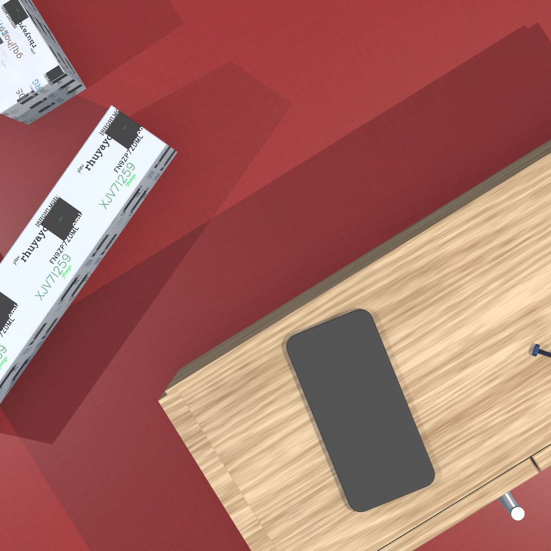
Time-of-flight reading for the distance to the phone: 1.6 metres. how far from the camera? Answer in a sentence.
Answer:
The depth at the phone is 1.6 metres.
